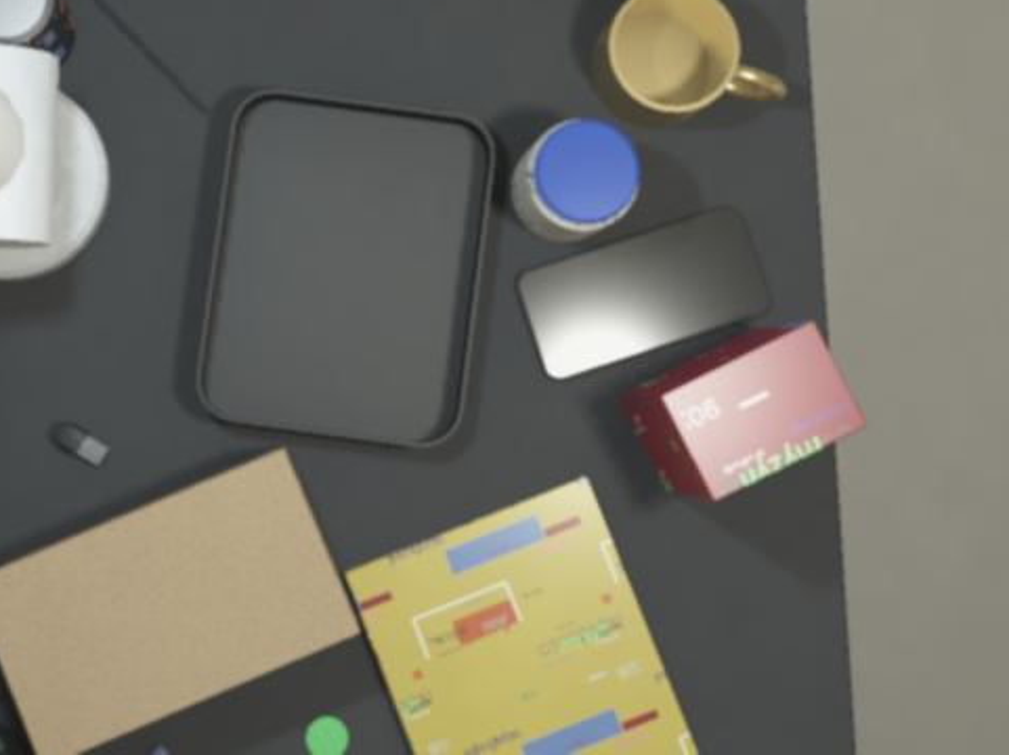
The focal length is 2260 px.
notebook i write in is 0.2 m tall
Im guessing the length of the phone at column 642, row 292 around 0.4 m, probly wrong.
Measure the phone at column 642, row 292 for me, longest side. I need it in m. 0.14
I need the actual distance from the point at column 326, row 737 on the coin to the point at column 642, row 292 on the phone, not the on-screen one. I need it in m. 0.32
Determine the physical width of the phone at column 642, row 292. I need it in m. 0.07
